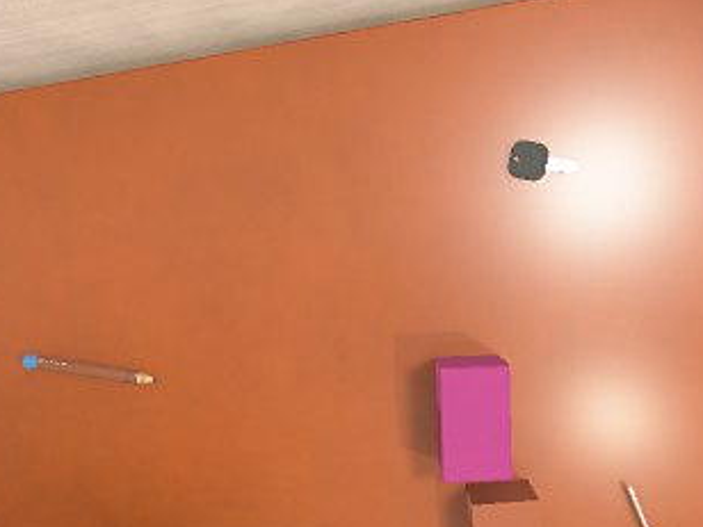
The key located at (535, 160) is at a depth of 19 in.
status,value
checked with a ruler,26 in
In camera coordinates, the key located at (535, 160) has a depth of 26 in.
